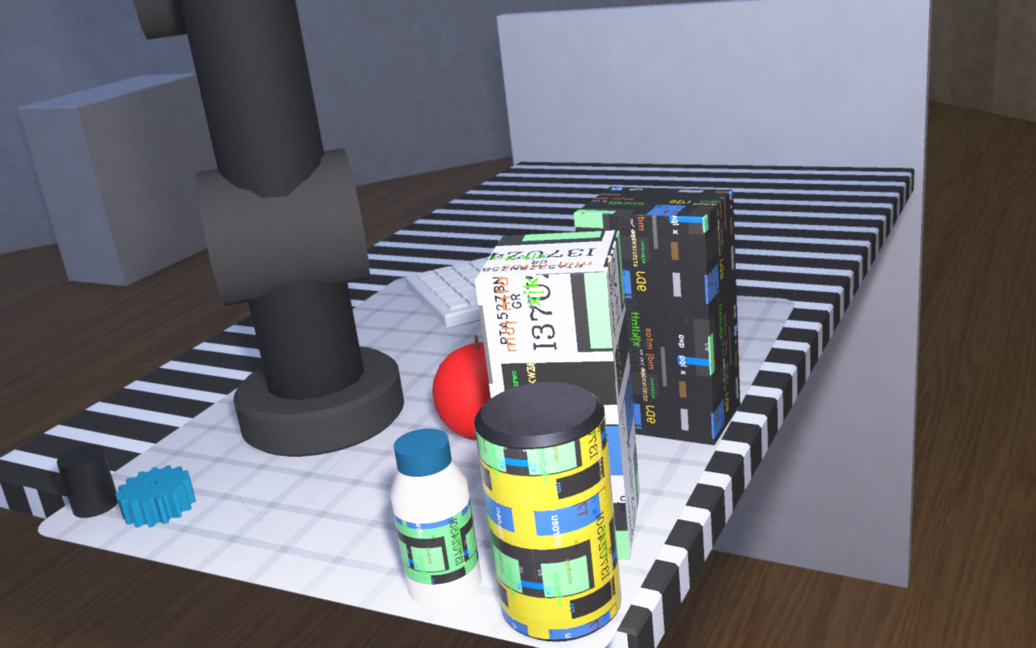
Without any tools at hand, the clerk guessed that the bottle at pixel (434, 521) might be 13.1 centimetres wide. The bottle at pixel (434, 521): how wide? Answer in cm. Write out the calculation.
Distance from the camera ≈ 56.8 cm
Edge pixels: (395, 523), (471, 511)
Size in pixels = √((471 − 395)² + (523 − 511)²) = 77 px
Focal length ≈ 1040 px
Real size = distance from the camera × size in pixels / focal length = 56.8 × 77 / 1040 = 4.2 cm
